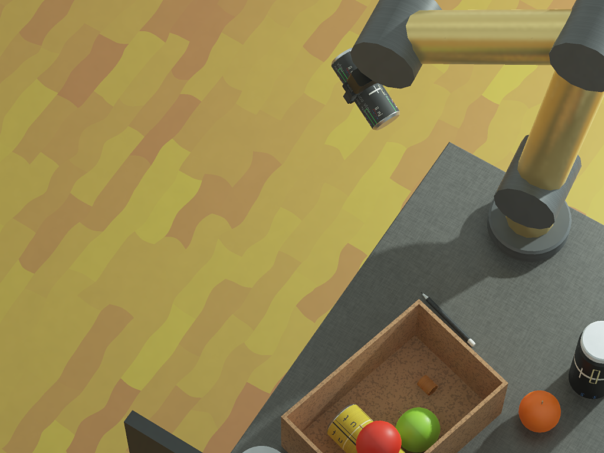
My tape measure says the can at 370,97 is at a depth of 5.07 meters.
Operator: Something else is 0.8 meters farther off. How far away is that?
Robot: 5.87 meters
